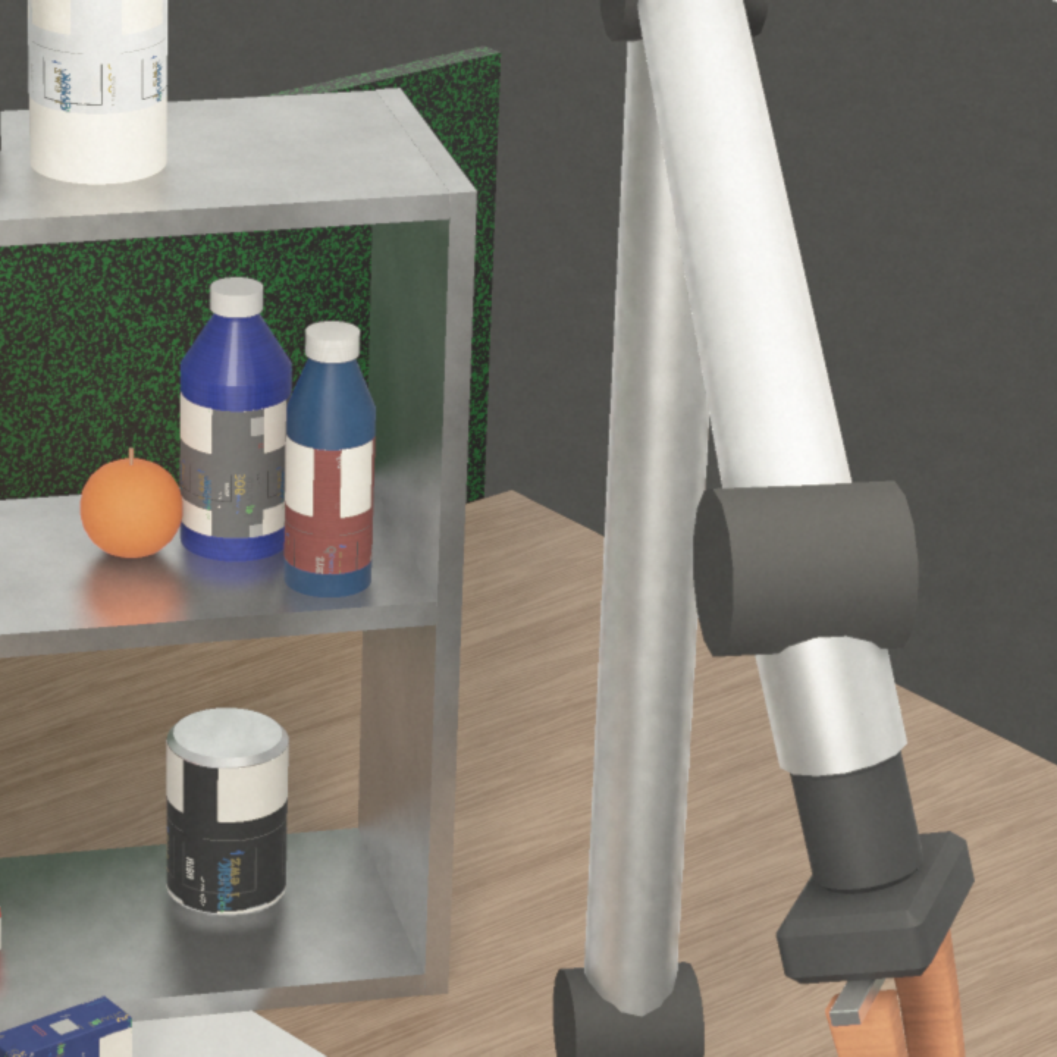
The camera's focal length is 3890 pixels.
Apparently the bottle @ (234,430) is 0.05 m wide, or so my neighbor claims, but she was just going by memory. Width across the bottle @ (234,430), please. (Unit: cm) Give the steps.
Depth ≈ 224.1 cm
Edges: (181, 419), (285, 419)
Size in the image = 285 - 181 = 104 px
True size = depth · size in the image / focal length = 224.1 · 104 / 3890 = 6.0 cm
